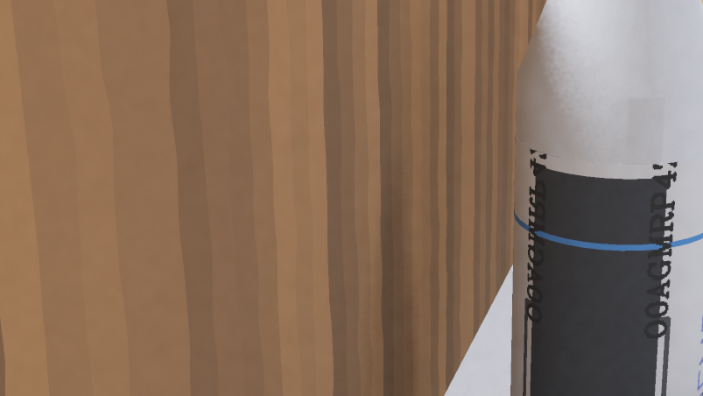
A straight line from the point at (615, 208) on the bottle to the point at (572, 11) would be 2 in long.
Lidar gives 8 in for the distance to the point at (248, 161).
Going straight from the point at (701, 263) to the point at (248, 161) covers 5 in.
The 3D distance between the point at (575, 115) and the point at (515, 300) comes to 2 in.
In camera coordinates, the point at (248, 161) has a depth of 8 in.
